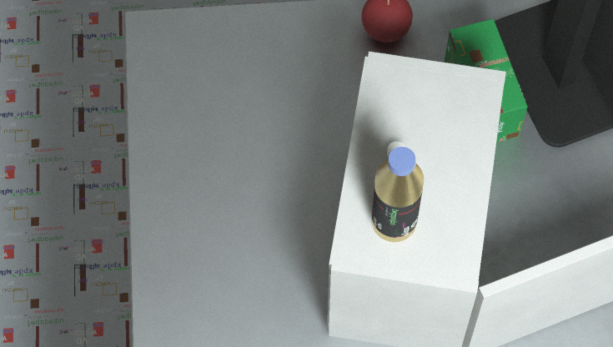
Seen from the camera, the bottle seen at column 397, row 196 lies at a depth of 1.72 m.
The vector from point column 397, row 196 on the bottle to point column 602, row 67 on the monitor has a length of 0.49 m.
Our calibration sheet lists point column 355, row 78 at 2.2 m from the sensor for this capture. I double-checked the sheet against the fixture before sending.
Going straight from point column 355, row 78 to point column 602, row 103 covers 0.35 m.
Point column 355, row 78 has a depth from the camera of 2.2 m.
